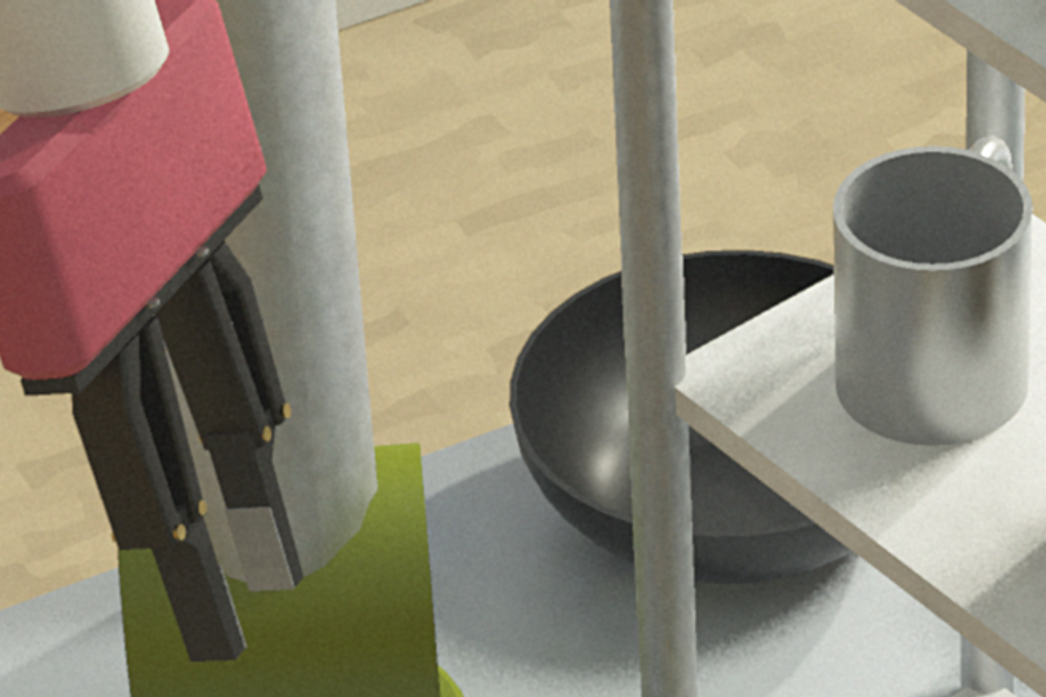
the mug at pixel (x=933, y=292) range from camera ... 1.82m
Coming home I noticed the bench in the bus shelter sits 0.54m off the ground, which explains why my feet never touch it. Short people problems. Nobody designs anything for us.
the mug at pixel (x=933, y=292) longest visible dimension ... 0.1m
